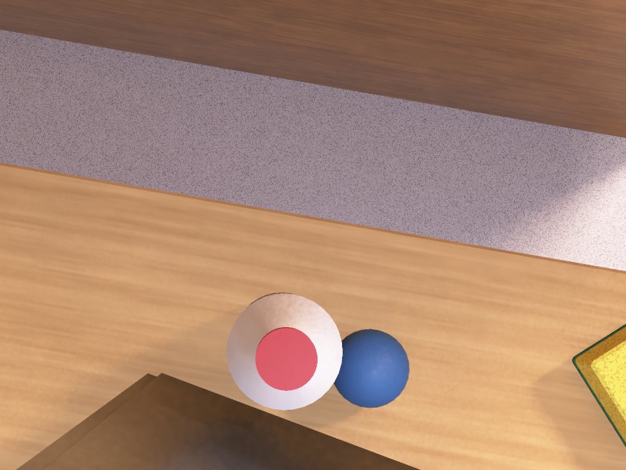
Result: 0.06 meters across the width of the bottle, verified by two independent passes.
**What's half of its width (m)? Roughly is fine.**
0.03 meters

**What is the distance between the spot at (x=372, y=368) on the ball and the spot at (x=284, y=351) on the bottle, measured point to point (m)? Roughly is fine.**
0.13 meters

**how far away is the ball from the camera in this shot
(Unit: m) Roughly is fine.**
0.54 meters

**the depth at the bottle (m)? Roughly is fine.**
0.43 meters

